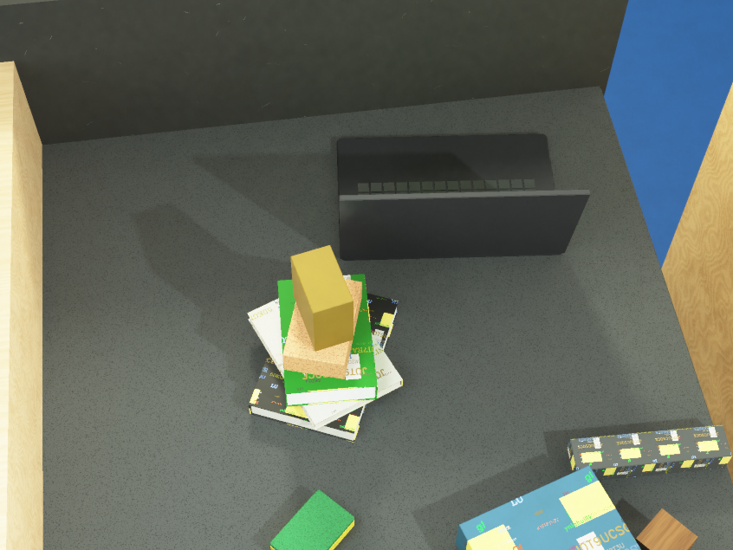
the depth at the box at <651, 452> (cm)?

roughly 154 cm

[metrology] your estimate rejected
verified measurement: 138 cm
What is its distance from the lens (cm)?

138 cm

